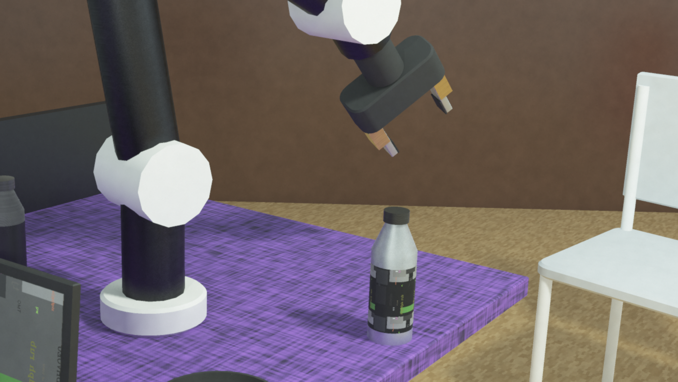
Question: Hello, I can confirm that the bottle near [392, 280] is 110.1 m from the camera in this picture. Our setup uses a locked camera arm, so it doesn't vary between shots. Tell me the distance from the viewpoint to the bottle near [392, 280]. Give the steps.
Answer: 110.1 m can't be right, so I'll go by the picture.
Actual size: about 16.2 cm
Edges: (389, 345), (396, 206)
Apparent size = sqrt((396 - 389)^2 + (345 - 206)^2) = 139 px
Focal length: about 960 px
Distance from the camera = focal length * actual size / apparent size = 960 * 16.2 / 139 = 111.9 cm
